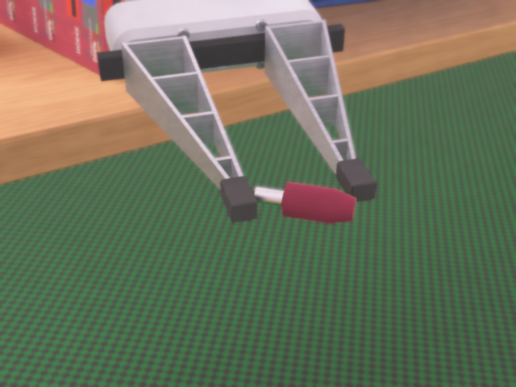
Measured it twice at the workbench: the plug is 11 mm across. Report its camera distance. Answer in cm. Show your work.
Physical span ≈ 1.1 cm (your figure)
Edge pixels: (301, 219), (306, 185)
Span in the image = √((306 - 301)² + (219 - 185)²) = 34 px
Focal length ≈ 850 px
Distance from the camera = focal length × physical span / span in the image = 850 × 1.1 / 34 = 27.5 cm
